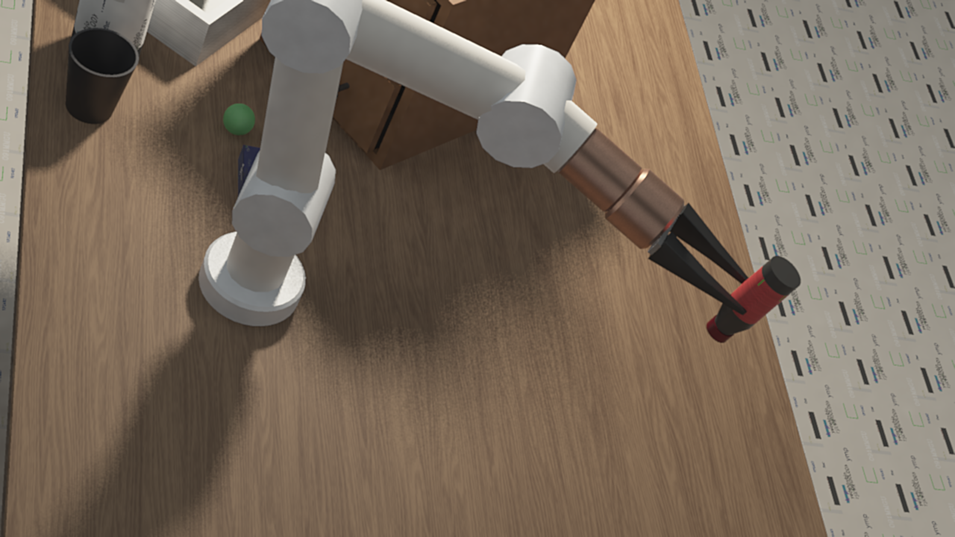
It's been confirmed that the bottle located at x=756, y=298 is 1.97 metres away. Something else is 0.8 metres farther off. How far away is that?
2.77 metres

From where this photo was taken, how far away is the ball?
about 2.27 metres

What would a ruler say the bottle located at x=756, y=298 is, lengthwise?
about 0.12 metres

